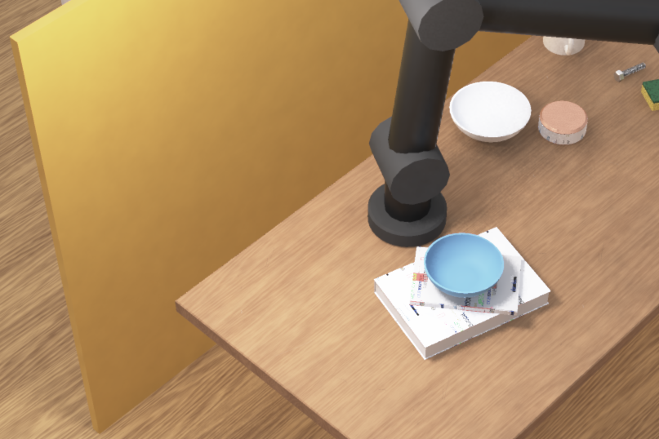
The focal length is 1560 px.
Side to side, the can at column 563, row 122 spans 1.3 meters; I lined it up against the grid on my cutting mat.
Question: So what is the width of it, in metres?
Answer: That 1.3 meters doesn't fit this picture. I'd estimate 0.08 meters.

